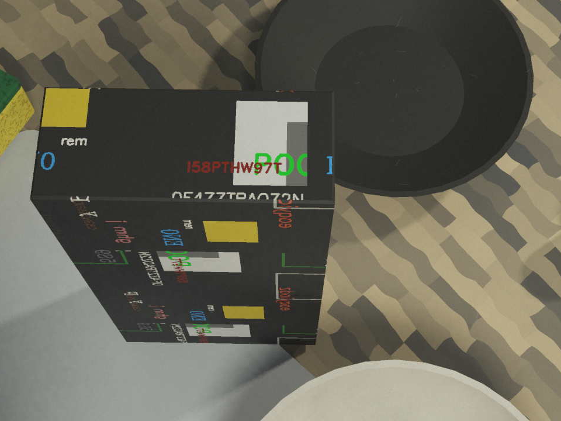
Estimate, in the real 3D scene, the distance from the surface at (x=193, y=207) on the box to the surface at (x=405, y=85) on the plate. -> 9.4 inches.
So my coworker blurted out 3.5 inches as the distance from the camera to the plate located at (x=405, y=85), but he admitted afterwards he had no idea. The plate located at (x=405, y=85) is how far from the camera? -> 18.9 inches.
